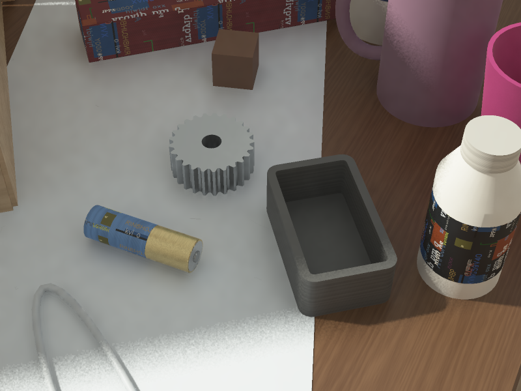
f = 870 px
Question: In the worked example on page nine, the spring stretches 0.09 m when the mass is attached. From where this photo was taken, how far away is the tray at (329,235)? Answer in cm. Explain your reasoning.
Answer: True size ≈ 6.2 cm
Edges: (279, 250), (379, 217)
Apparent size = √((379 - 279)² + (250 - 217)²) = 105 px
Distance from the camera = focal length · true size / apparent size = 870 · 6.2 / 105 = 51.4 cm
